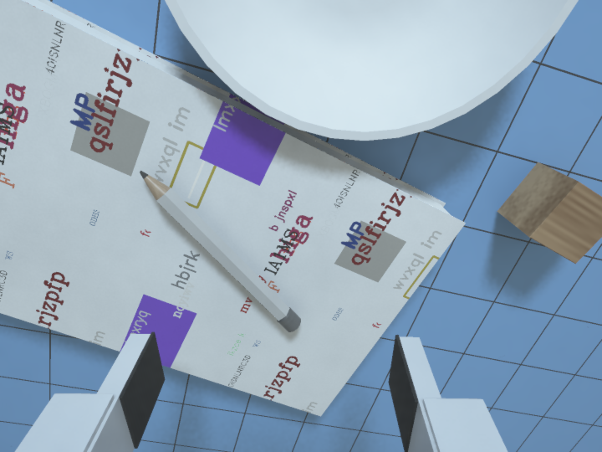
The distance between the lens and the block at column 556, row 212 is 0.155 meters.
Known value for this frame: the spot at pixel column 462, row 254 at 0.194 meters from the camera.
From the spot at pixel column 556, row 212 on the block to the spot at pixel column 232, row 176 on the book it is 0.129 meters.
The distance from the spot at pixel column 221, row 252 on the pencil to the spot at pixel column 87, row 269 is 0.059 meters.
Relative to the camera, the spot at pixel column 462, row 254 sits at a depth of 0.194 meters.
